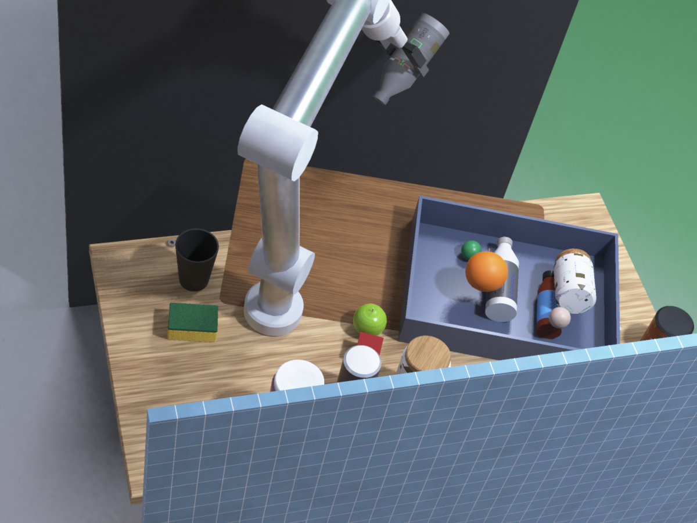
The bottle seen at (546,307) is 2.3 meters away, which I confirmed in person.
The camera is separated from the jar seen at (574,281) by 2.3 meters.
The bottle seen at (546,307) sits 2.3 meters from the camera.
